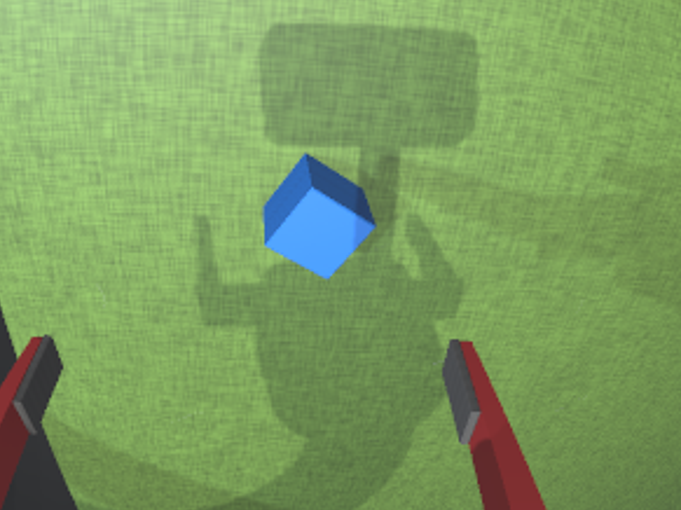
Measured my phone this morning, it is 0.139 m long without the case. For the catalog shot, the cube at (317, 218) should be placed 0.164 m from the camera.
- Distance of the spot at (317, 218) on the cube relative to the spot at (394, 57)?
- 0.077 m
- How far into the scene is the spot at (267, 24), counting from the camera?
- 0.206 m
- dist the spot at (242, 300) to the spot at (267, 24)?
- 0.147 m
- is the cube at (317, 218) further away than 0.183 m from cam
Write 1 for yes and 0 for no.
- 1
